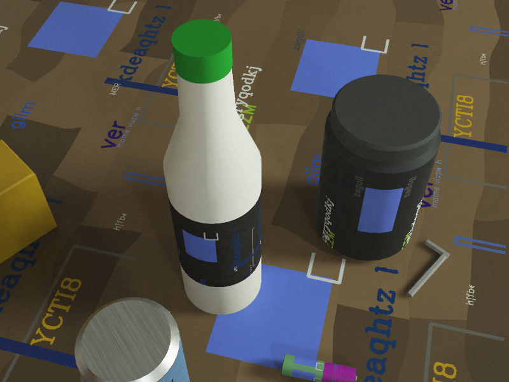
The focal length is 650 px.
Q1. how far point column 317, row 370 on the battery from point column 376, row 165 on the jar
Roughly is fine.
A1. Approximately 14 cm

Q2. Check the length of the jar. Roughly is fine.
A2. Approximately 14 cm

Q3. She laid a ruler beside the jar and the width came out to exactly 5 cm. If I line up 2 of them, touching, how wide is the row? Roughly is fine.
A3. 10 cm

